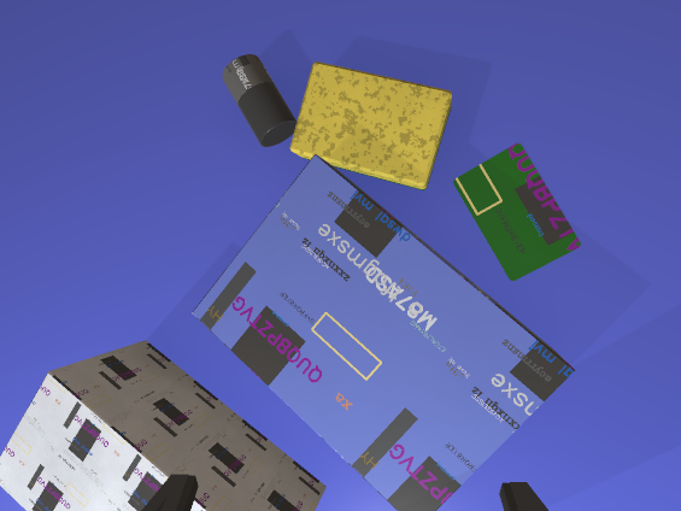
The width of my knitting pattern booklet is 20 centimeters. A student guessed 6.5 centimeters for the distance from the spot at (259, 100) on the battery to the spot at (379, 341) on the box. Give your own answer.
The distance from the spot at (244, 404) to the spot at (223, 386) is 2.3 centimeters.
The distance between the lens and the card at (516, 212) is 31.9 centimeters.
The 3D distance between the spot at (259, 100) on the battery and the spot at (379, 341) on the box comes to 19.4 centimeters.
